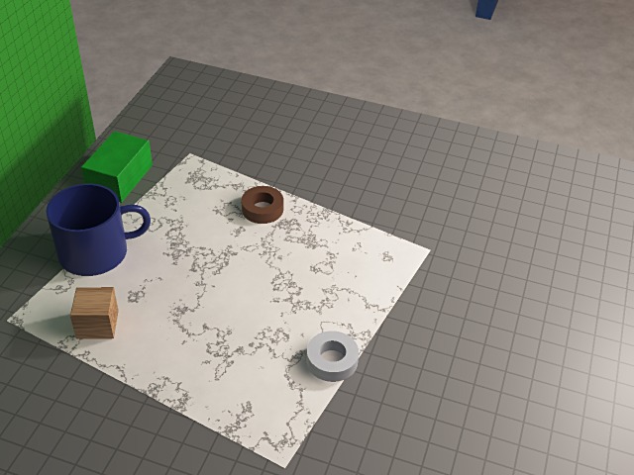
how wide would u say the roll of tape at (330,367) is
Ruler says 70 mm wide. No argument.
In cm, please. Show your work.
Physical span = 7.0 cm (as stated)
There's nothing to calculate: the width is 7.0 cm.
